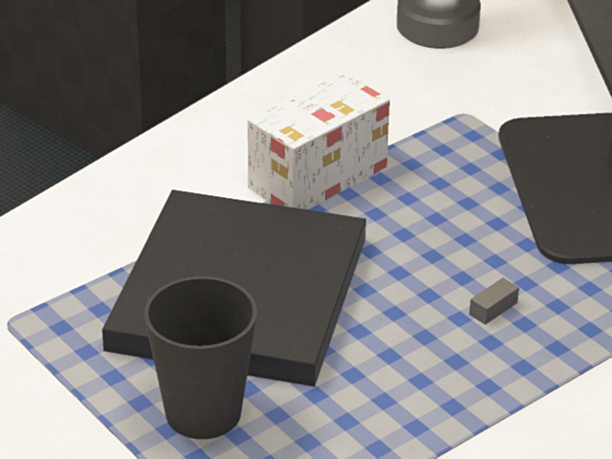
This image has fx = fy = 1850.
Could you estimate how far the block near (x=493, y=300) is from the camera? 1.54 m
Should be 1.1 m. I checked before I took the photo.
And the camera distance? 1.1 m
